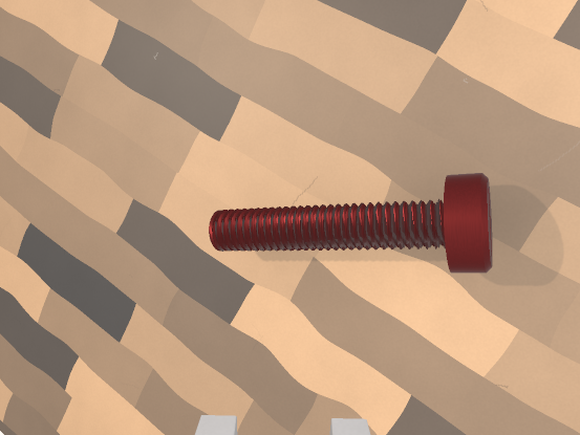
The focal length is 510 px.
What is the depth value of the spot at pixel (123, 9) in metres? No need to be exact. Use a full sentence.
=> The camera sees the spot at pixel (123, 9) at a depth of 0.22m.
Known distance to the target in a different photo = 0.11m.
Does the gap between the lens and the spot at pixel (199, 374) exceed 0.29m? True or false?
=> False.
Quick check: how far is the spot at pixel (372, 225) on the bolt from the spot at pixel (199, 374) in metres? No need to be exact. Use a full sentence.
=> Between the spot at pixel (372, 225) on the bolt and the spot at pixel (199, 374), the distance is 0.11m.
